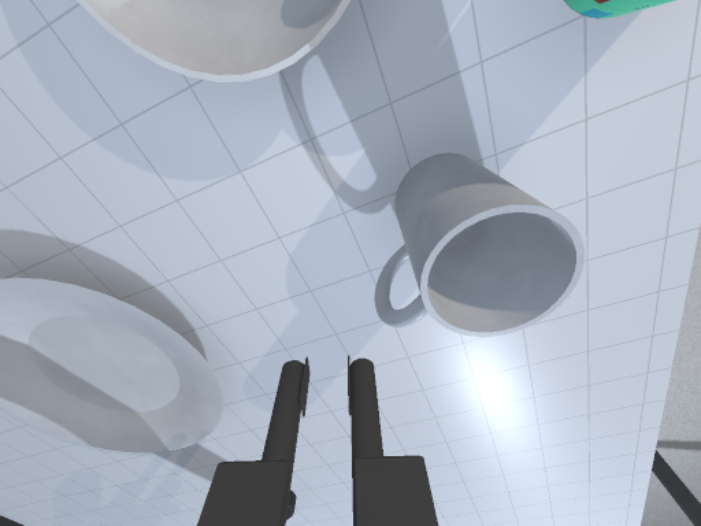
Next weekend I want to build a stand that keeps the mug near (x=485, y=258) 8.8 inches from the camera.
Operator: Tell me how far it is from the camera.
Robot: Around 7.3 inches
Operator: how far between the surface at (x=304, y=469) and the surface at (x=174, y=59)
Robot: Around 18.4 inches
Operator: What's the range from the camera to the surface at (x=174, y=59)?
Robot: Around 5.8 inches
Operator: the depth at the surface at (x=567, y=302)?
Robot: Around 10 inches
